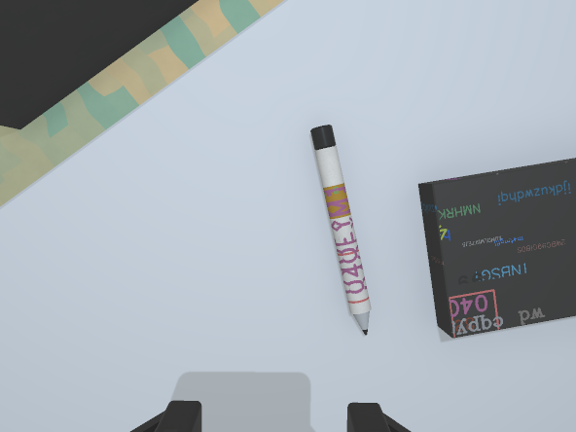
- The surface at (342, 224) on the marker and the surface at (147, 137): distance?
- ~13.7 cm.
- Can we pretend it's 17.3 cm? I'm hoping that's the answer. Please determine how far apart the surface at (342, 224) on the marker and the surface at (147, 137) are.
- ~13.7 cm.
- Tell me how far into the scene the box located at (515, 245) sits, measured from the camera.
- ~28.7 cm.
